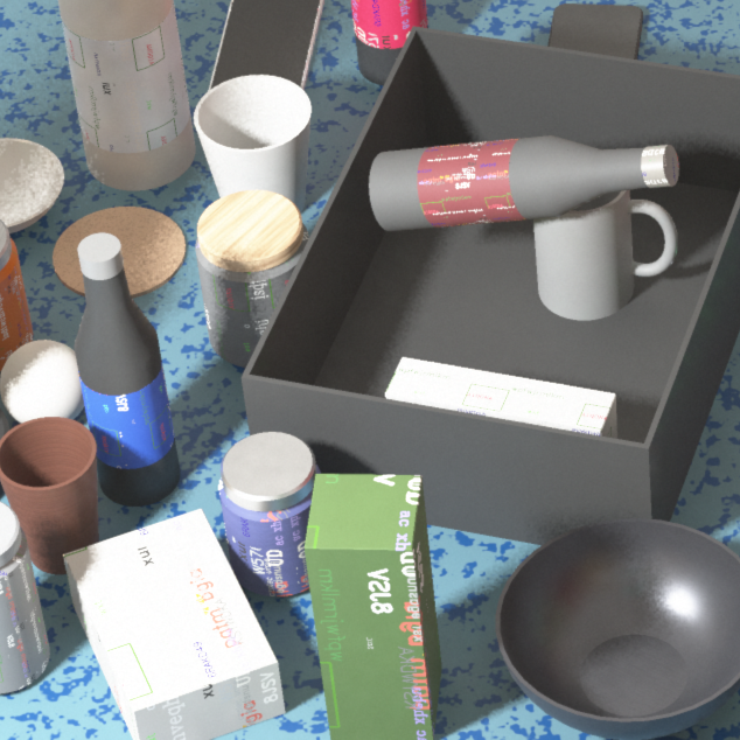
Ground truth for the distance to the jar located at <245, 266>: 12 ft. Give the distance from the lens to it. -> 12 ft
